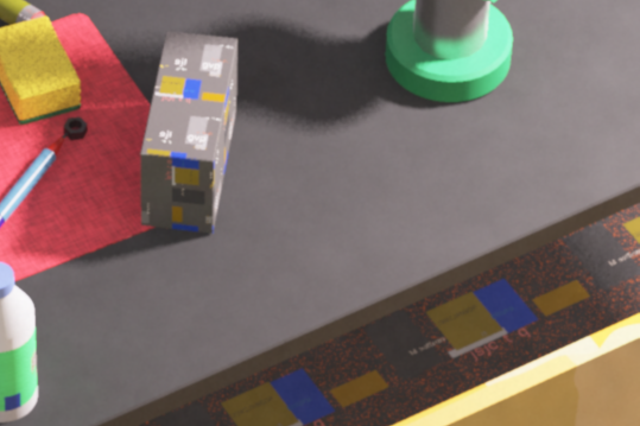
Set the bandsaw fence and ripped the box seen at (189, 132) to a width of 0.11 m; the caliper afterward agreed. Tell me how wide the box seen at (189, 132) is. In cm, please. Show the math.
Real size = 11.0 cm (your figure)
Answer: 11.0 cm
